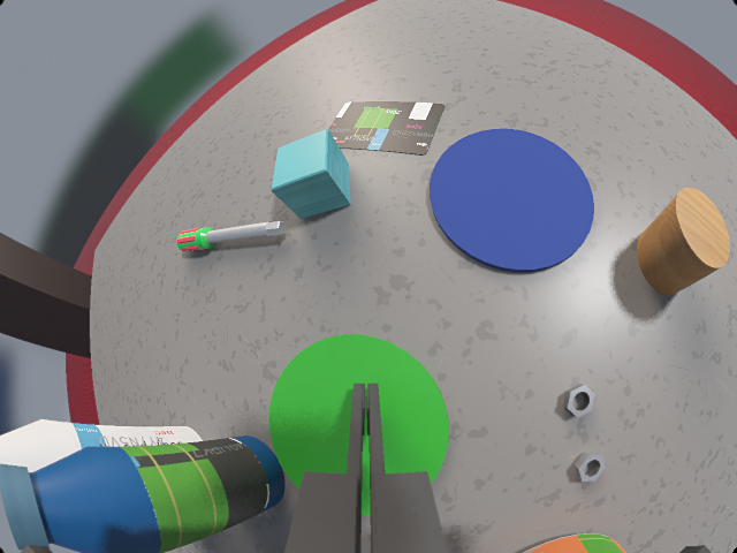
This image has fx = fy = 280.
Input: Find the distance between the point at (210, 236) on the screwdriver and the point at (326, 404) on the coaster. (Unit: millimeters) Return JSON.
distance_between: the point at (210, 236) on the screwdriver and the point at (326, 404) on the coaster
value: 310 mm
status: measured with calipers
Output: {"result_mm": 310}
